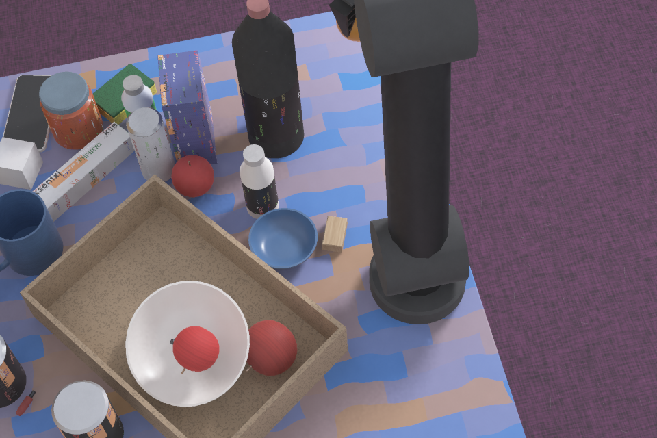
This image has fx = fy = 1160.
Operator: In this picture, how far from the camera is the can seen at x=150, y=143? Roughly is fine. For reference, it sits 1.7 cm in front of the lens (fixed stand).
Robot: About 1.7 m, going by the photo. Is 1.7 cm a typo?
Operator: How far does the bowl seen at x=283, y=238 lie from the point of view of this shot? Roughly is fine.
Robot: 1.7 m from the camera.
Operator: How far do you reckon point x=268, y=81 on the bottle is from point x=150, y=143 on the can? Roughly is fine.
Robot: It's about 0.2 m.
